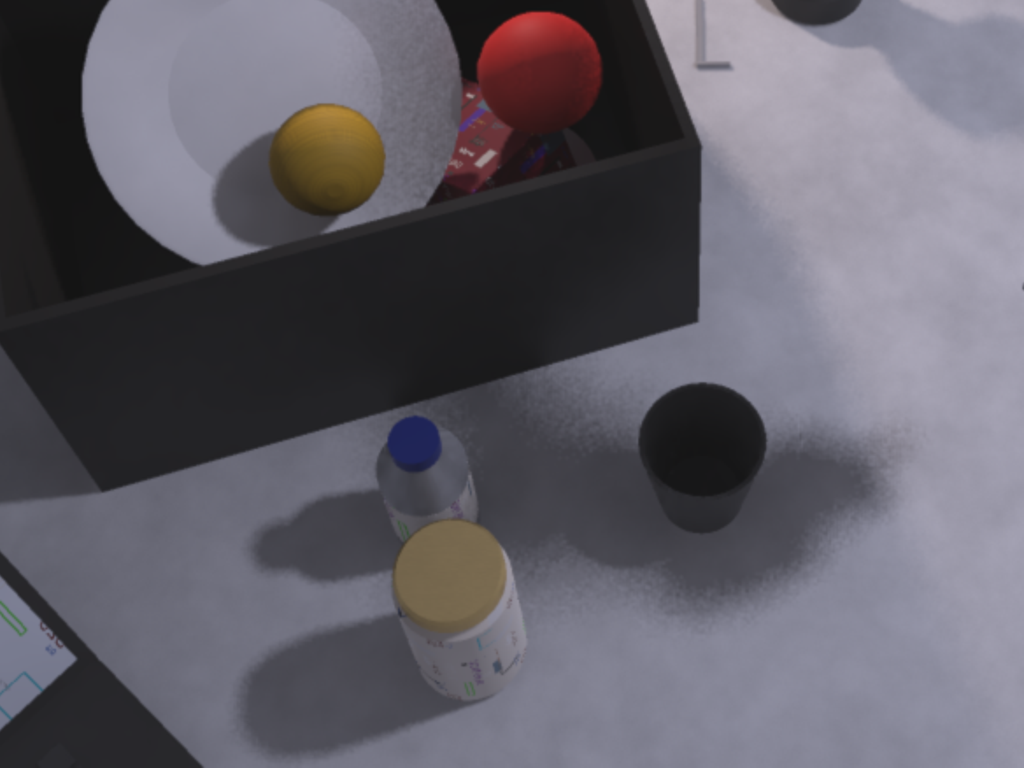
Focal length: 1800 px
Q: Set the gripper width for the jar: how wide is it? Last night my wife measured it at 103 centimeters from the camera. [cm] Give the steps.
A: Distance from the camera = 103.0 cm (your figure)
Opposite edges: (403, 627), (517, 590)
Size in the image = sqrt((517 - 403)^2 + (627 - 590)^2) = 120 px
Real size = distance from the camera * size in the image / focal length = 103.0 * 120 / 1800 = 6.9 cm
